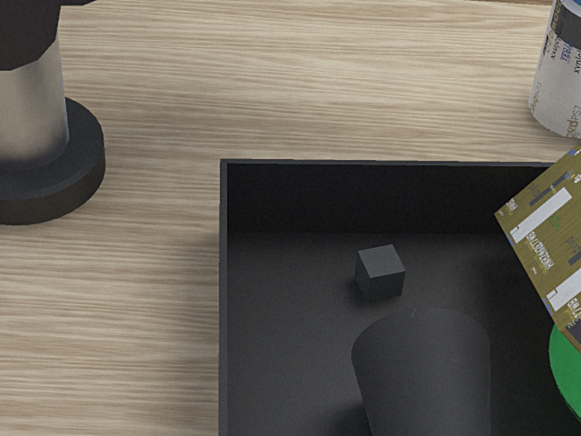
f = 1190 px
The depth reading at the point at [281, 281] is 88.3 cm.
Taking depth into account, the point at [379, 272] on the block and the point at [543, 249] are 13.2 cm apart.
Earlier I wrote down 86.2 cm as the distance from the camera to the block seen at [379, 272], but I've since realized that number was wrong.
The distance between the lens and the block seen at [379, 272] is 85.7 cm.
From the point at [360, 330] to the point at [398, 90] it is 27.9 cm.
